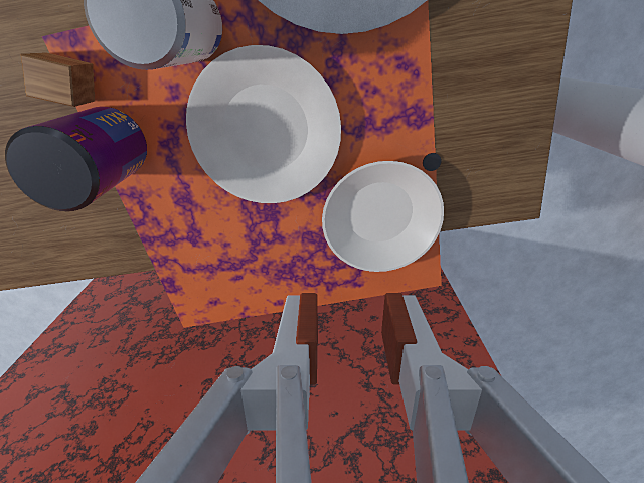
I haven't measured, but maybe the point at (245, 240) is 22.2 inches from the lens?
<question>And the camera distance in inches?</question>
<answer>18.2</answer>
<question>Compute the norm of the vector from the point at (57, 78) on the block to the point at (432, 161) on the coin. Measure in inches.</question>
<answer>14.9</answer>
